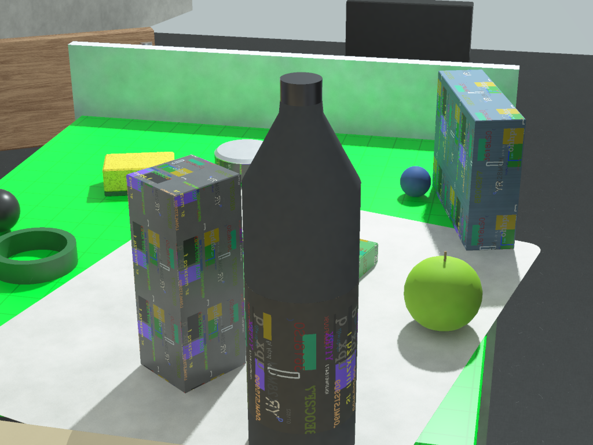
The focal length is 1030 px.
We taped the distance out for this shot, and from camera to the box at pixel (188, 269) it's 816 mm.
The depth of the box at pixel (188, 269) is 816 mm.
